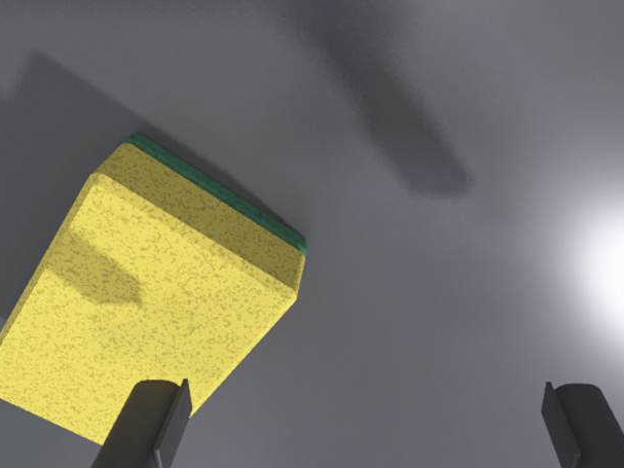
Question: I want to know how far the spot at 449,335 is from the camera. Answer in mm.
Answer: 187 mm

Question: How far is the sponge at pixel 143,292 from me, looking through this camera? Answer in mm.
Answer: 155 mm

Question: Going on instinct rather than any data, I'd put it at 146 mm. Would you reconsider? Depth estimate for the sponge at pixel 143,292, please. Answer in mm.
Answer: 155 mm

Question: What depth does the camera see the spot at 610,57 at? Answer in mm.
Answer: 136 mm

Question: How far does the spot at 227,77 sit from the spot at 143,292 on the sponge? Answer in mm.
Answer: 59 mm

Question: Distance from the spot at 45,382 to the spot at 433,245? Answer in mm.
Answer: 120 mm

